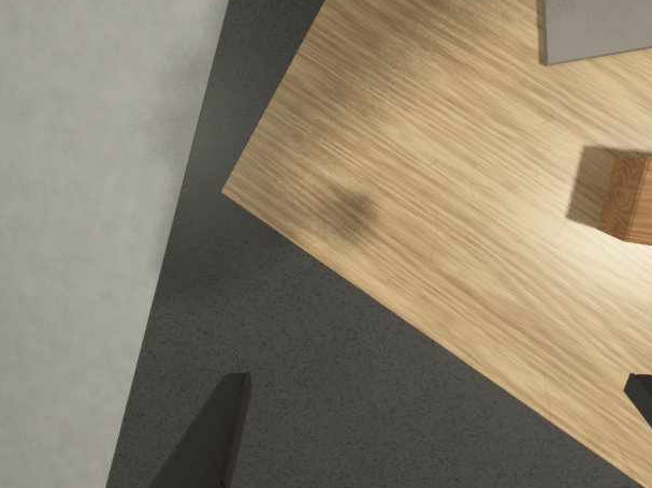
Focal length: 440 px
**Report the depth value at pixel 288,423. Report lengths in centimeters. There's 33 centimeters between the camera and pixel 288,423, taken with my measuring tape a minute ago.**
33 centimeters from the camera.

